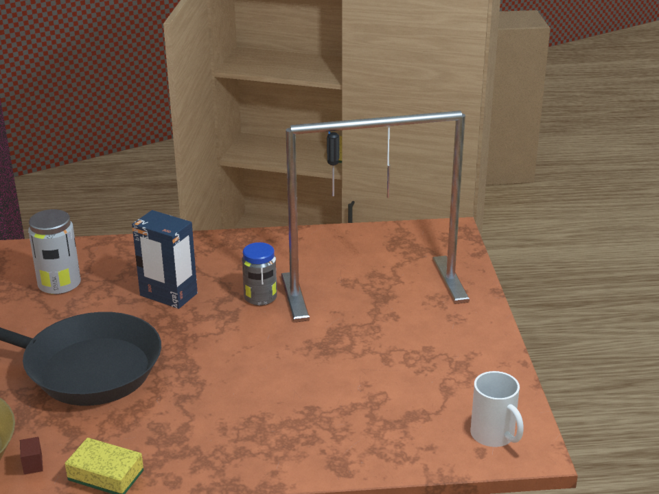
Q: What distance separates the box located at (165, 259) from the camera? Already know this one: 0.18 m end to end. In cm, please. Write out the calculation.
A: True size ≈ 18.0 cm, as given
Edges: (161, 212), (168, 305)
Size in the image = √((168 - 161)² + (305 - 212)²) = 93 px
Focal length ≈ 1100 px
Depth = focal length × true size / size in the image = 1100 × 18.0 / 93 = 212.9 cm
